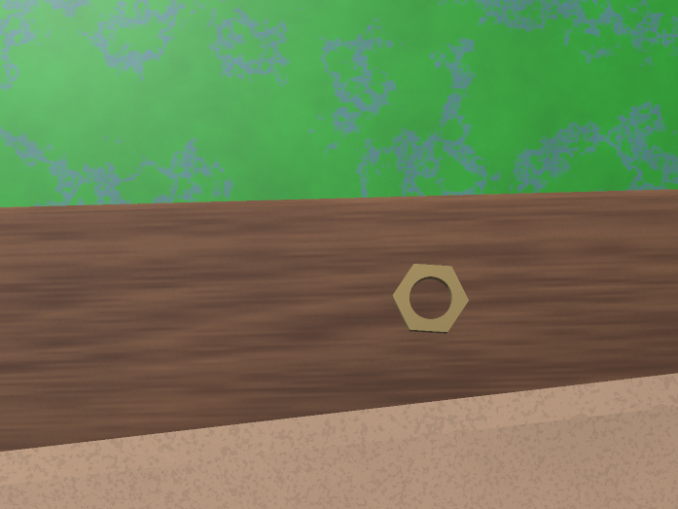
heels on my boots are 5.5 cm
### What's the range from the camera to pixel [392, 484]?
48 cm

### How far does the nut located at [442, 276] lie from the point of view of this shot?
47.8 cm

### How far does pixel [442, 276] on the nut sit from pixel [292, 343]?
4.9 cm

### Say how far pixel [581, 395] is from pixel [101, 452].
10.7 cm

